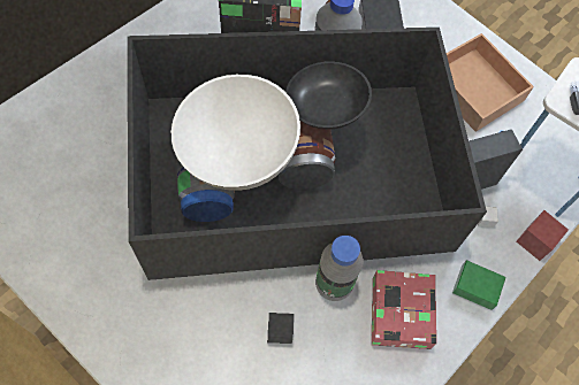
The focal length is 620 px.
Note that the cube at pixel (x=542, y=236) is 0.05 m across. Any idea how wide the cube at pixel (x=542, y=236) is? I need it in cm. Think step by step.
Physical size: about 5.0 cm (given)
There's nothing to calculate: the width is 5.0 cm.
